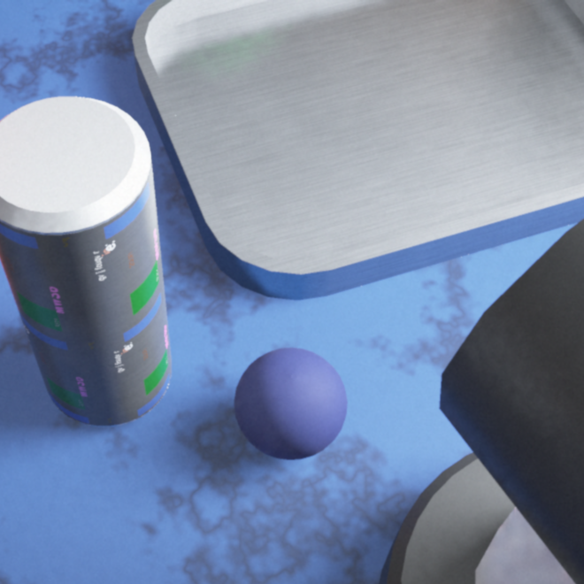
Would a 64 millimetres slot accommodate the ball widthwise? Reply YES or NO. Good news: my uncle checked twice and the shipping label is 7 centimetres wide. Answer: YES
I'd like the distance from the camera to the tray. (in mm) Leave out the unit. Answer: 439
